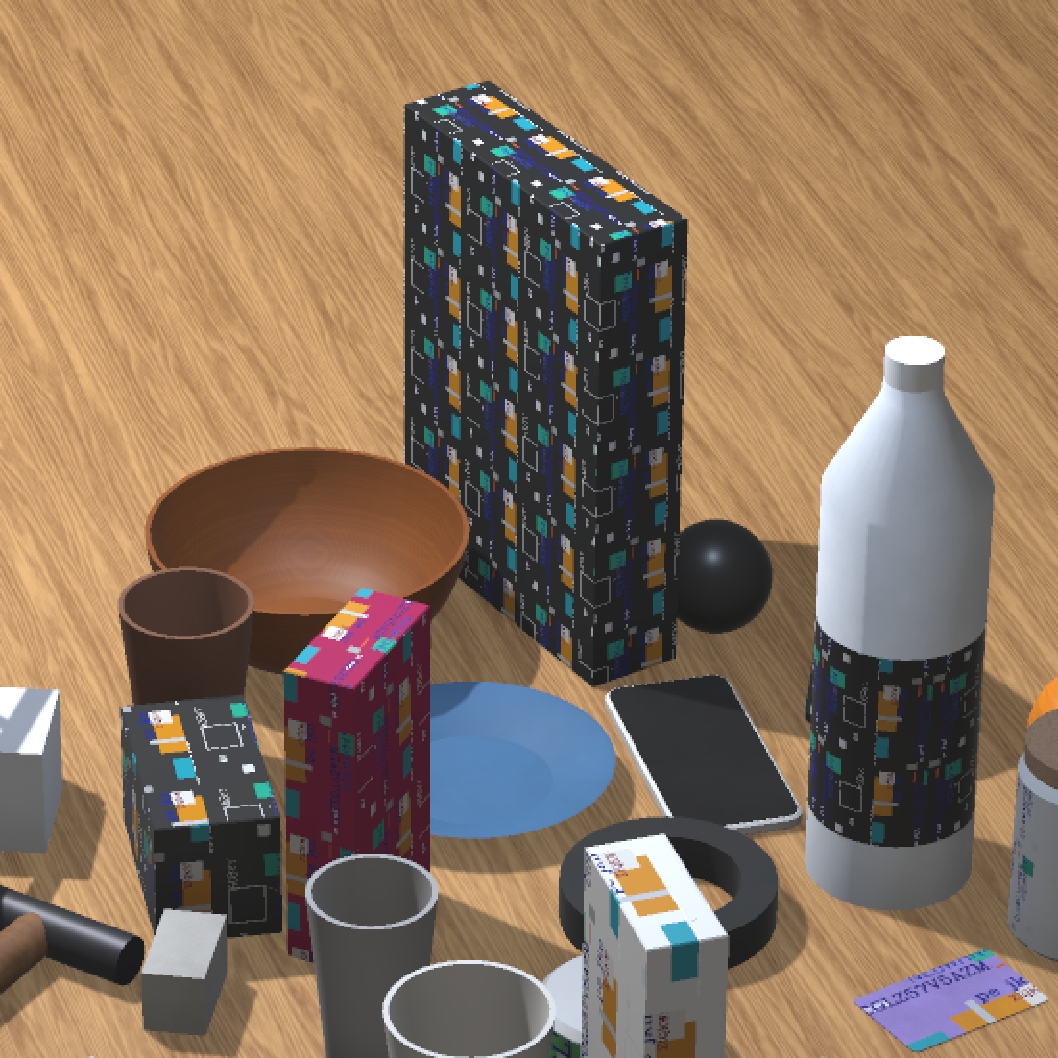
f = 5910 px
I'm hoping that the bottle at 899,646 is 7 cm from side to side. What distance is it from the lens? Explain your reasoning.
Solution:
Real size ~ 8.6 cm
Edges: (817, 619), (986, 626)
Size in the image = sqrt((986 - 817)**2 + (626 - 619)**2) = 169 px
Distance from the camera = focal length * real size / size in the image = 5910 * 8.6 / 169 = 300.7 cm
